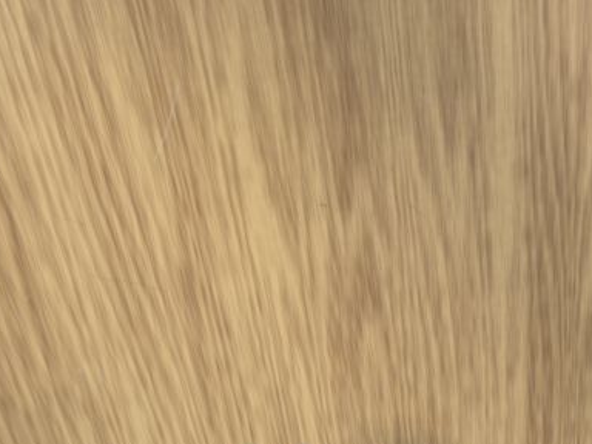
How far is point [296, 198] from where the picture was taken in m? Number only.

0.194

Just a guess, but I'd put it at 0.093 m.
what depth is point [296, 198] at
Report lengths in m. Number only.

0.194

